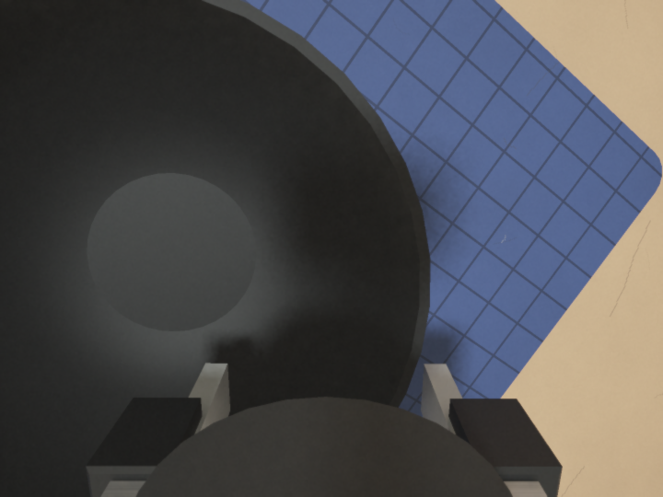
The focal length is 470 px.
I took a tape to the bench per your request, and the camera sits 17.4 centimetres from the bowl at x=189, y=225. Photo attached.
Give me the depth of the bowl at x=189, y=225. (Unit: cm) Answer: 17.4 centimetres
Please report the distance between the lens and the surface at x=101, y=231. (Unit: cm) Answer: 16.9 centimetres
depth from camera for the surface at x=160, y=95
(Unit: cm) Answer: 14.9 centimetres
